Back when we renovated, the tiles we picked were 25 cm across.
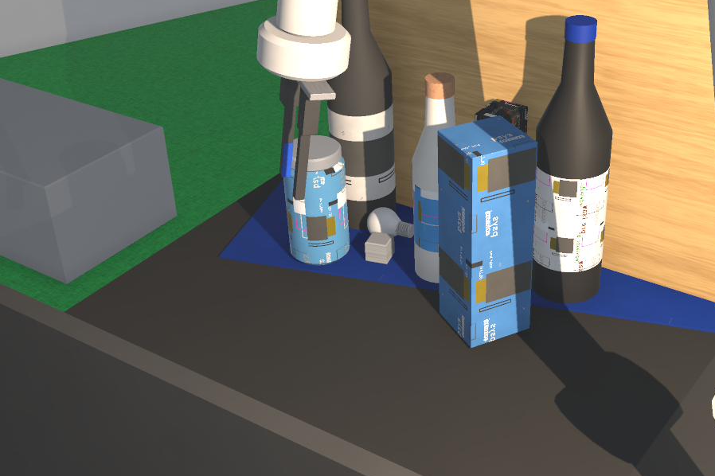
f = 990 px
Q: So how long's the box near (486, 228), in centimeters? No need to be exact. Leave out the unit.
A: 23
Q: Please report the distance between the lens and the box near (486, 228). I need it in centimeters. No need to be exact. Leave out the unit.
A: 93
